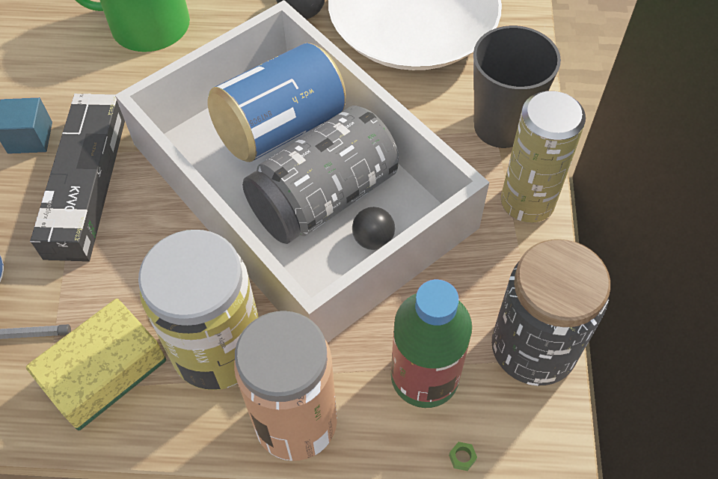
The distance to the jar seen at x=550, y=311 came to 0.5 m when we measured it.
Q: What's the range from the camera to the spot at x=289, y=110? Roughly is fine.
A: 0.61 m.
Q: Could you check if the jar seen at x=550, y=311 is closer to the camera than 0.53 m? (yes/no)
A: Yes.
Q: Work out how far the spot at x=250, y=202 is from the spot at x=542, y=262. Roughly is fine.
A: 0.24 m.
